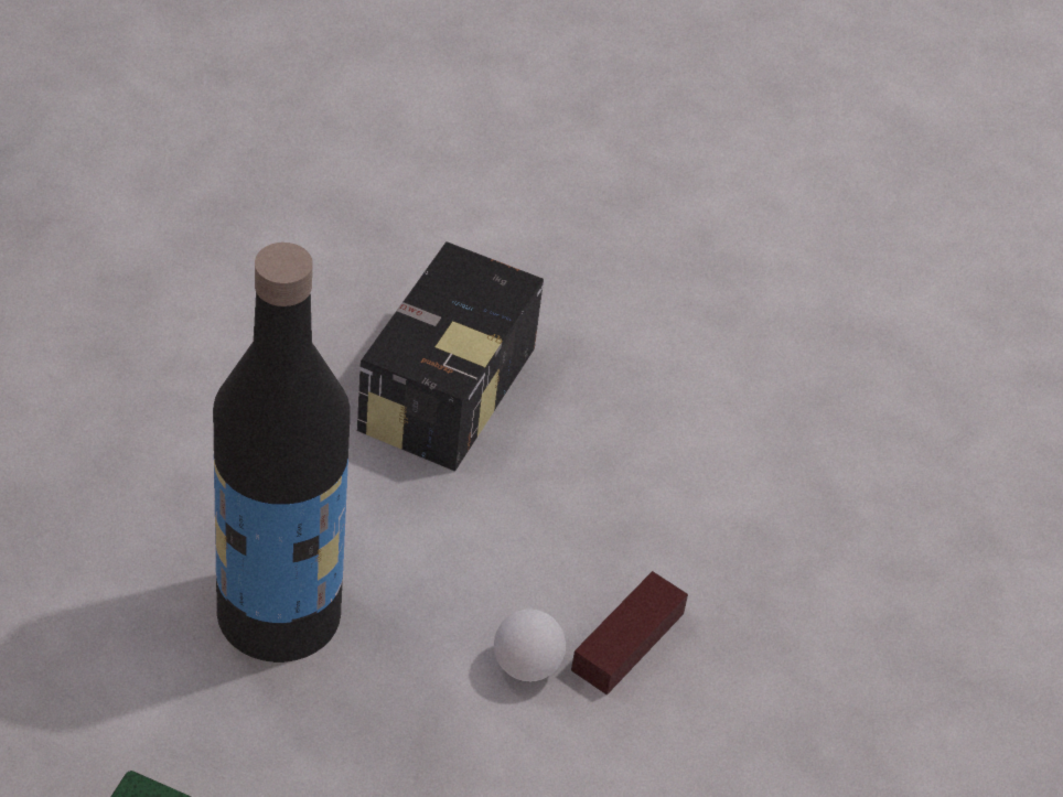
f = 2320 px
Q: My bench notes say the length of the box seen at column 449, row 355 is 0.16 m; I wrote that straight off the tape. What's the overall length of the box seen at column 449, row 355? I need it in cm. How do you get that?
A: Actual size = 16.0 cm (from the question)
No estimate is needed, so the answer is 16.0 cm.
